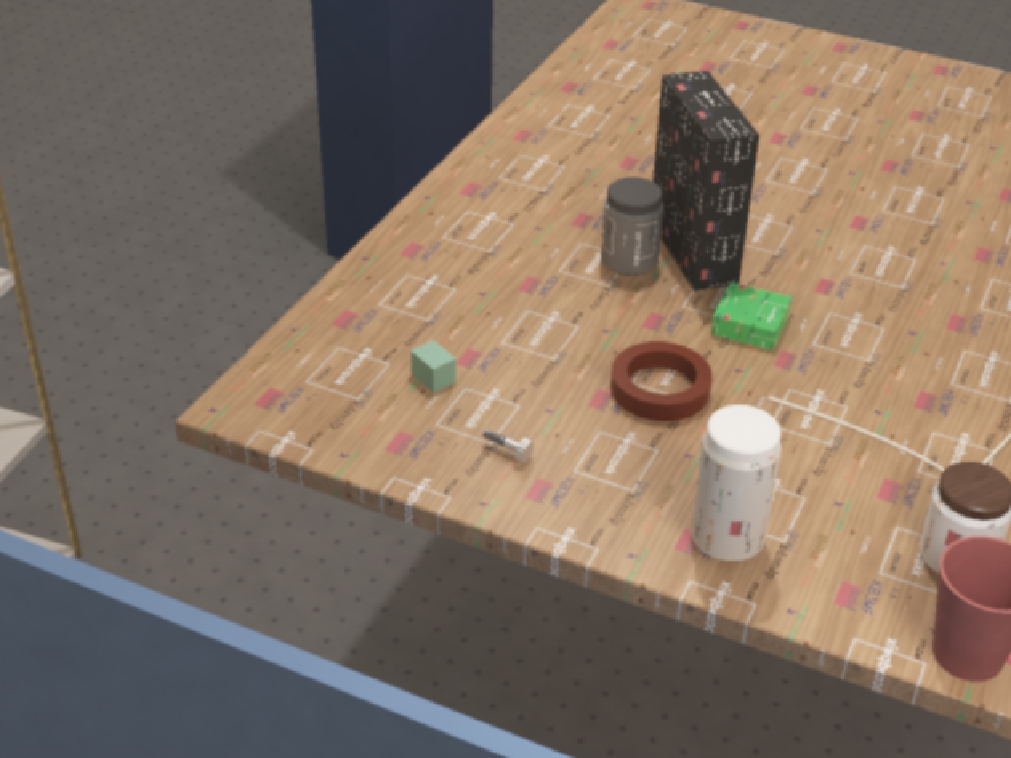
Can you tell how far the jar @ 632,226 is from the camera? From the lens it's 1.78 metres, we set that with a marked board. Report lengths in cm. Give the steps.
Distance from the camera = 178.0 cm (from the question)
There's nothing to calculate: the depth is 178.0 cm.
